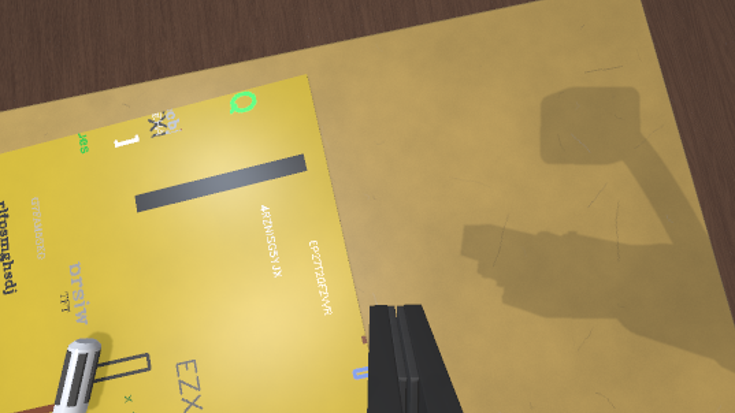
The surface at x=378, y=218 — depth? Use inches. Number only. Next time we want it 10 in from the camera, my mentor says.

9.8

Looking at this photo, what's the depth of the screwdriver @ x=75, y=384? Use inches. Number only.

9.1

